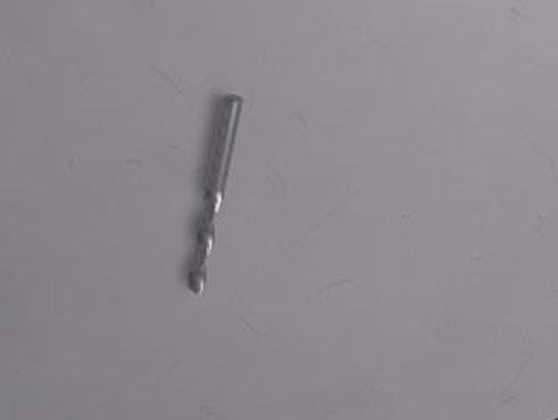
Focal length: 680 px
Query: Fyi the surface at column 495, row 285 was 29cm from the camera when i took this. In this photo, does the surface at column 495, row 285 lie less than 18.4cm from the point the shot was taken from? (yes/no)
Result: No
